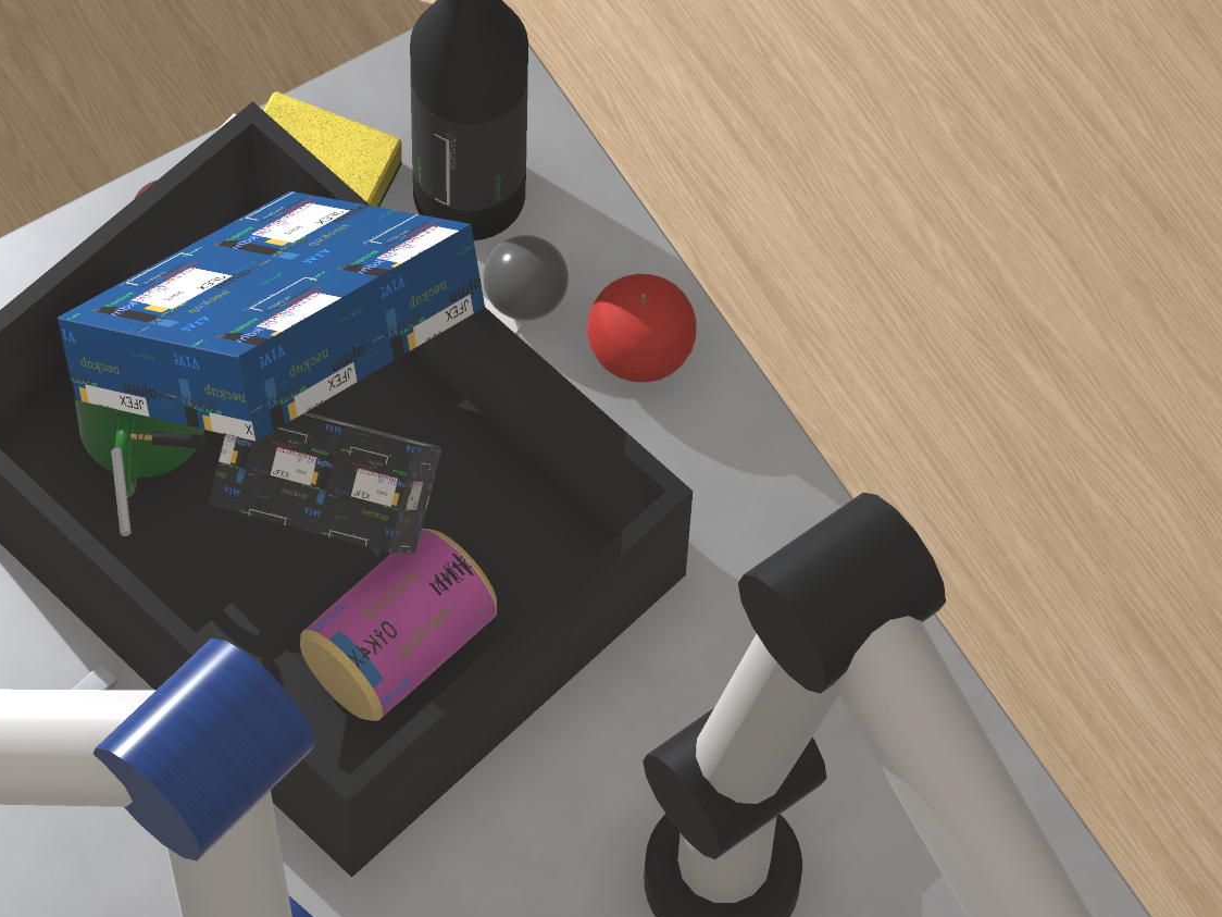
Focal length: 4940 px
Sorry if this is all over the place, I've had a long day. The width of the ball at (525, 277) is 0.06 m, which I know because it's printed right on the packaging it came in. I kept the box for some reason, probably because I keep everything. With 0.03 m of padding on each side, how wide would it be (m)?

0.12 m

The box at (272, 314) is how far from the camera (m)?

3.25 m

